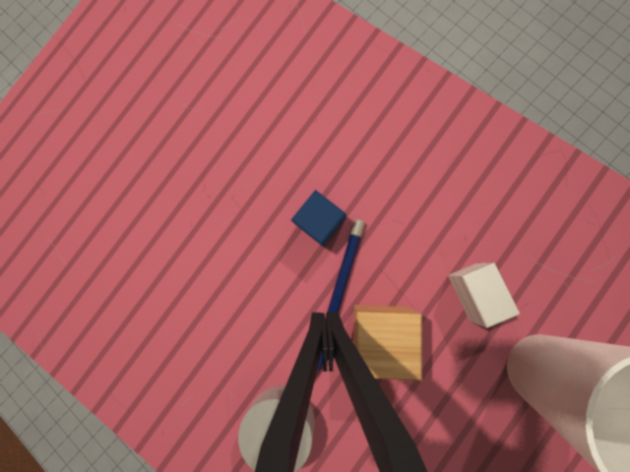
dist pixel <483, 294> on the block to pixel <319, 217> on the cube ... 133 millimetres
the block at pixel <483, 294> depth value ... 225 millimetres
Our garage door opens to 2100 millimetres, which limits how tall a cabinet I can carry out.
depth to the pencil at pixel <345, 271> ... 257 millimetres
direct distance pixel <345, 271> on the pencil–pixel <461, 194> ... 120 millimetres
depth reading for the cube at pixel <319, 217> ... 240 millimetres
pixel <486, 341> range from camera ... 252 millimetres
